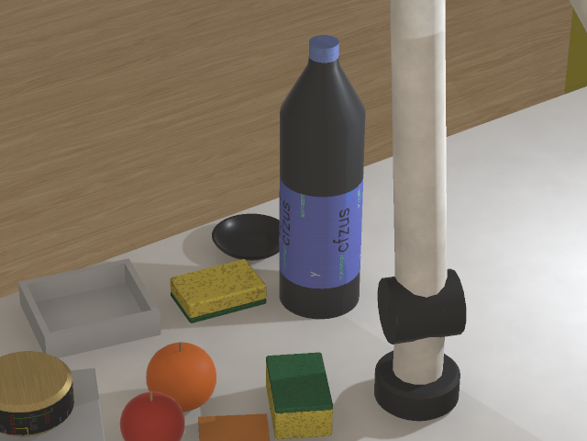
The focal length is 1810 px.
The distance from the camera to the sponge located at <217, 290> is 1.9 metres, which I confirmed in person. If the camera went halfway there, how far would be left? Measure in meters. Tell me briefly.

That would be 0.95 metres.

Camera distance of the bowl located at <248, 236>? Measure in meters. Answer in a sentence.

The bowl located at <248, 236> has a depth from the camera of 2.02 metres.

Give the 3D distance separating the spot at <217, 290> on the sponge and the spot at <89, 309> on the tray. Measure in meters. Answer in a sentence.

The spot at <217, 290> on the sponge and the spot at <89, 309> on the tray are 0.14 metres apart.

